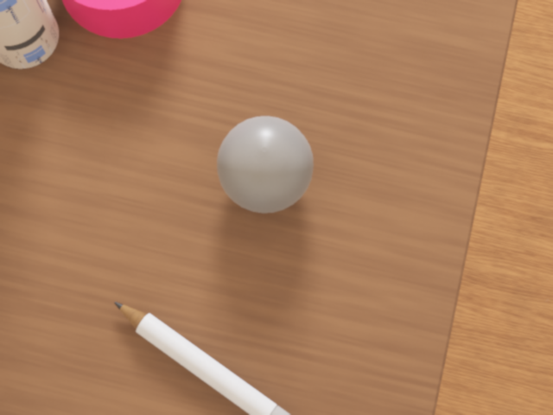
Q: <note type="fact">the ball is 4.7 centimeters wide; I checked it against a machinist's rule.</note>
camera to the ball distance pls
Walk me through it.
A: Physical size ≈ 4.7 cm (from the question)
Endpoints: (231, 198), (299, 130)
Size in pixels = sqrt((299 - 231)^2 + (198 - 130)^2) = 96 px
Focal length ≈ 1010 px
Distance = focal length * physical size / size in pixels = 1010 * 4.7 / 96 = 49.4 cm
